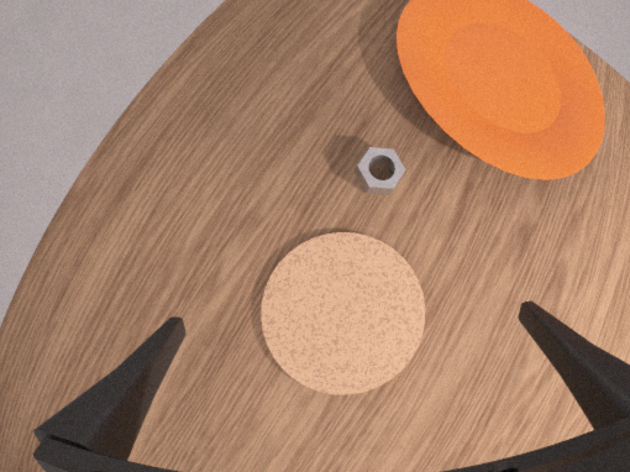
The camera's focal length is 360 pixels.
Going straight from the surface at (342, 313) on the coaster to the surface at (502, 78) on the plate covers 0.213 m.
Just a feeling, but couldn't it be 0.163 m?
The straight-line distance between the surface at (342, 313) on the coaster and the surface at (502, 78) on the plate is 0.213 m.
